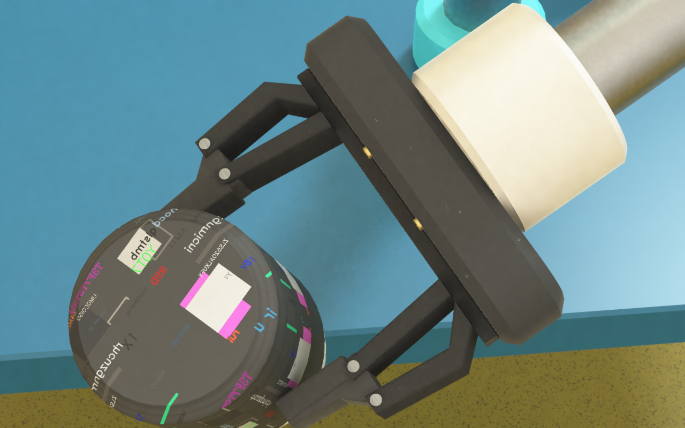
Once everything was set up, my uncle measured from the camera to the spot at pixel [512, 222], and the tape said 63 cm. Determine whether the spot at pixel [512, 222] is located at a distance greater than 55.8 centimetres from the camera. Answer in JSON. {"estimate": true}
